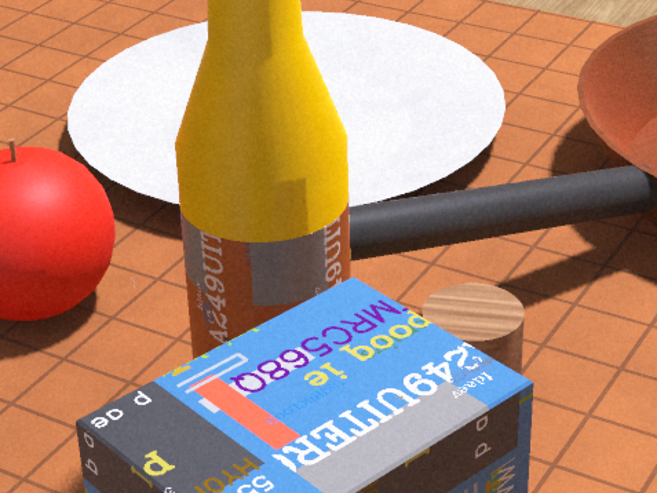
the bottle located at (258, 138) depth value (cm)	52.8
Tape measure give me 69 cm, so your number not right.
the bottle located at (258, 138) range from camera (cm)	69
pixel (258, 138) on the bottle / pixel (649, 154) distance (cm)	44.4
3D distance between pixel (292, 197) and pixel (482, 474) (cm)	21
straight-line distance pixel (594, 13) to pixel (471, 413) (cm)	298.8
